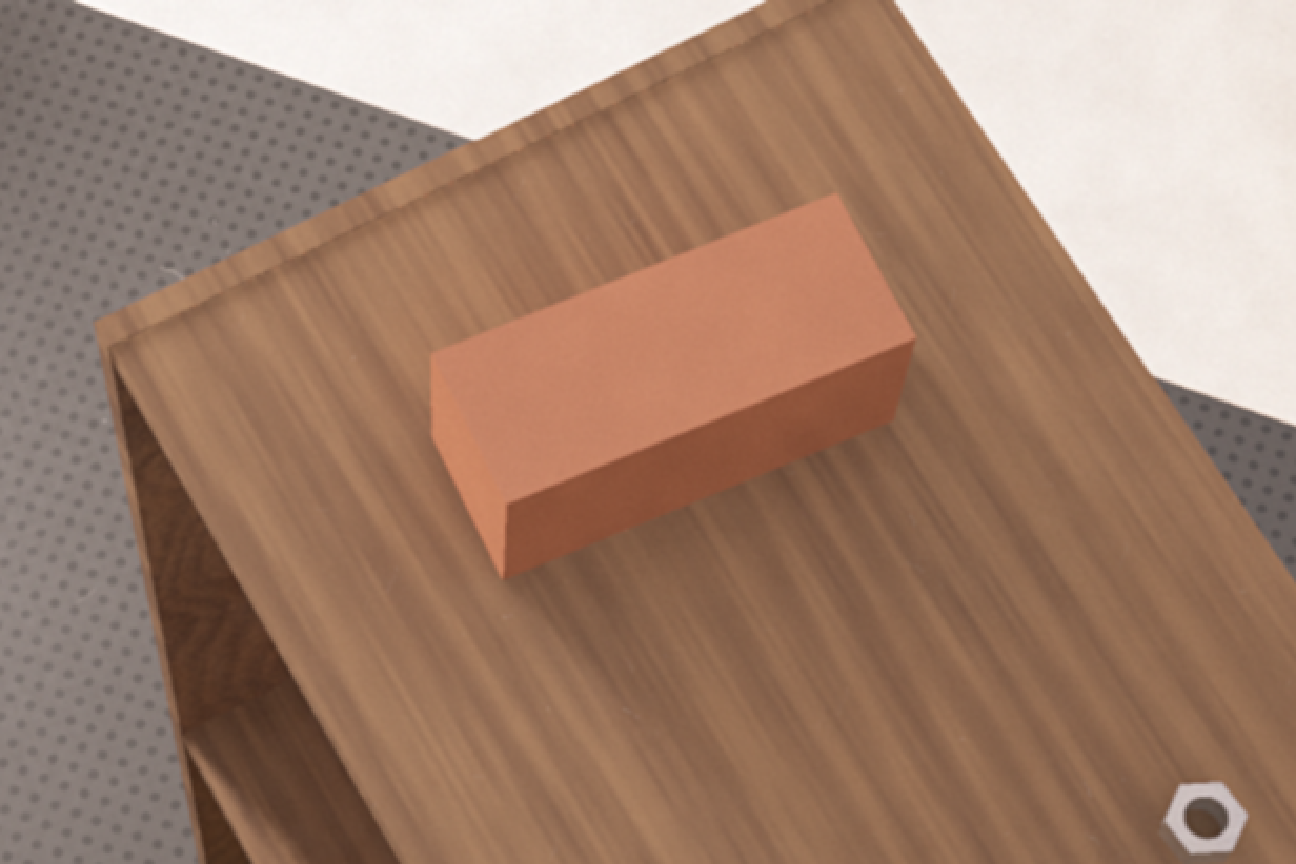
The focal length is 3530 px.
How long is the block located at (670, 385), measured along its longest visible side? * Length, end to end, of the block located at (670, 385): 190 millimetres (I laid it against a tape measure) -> 190 millimetres.
